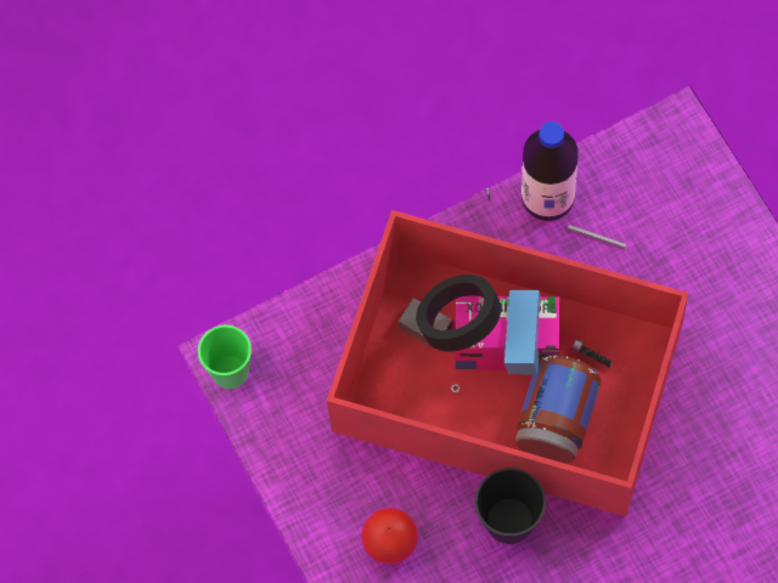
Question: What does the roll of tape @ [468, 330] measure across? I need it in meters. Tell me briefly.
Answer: Around 0.1 metres across.

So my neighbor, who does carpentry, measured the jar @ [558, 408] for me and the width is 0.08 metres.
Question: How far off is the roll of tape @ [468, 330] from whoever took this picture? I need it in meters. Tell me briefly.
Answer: That's 3.06 metres.

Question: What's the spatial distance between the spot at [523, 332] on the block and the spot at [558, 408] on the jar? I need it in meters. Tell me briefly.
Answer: 0.1 metres

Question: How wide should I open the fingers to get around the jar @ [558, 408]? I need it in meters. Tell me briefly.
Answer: That's given as 0.08 metres.

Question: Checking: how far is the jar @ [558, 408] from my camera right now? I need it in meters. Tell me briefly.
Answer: That's 3.09 metres.

